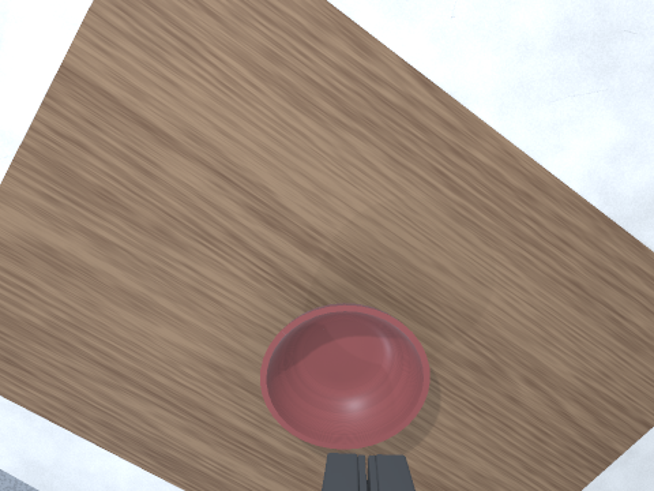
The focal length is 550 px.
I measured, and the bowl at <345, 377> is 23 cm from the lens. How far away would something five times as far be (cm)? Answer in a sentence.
Going by the figure you gave, it's 115 cm.
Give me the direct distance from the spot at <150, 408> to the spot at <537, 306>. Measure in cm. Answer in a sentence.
It comes to 17 cm.
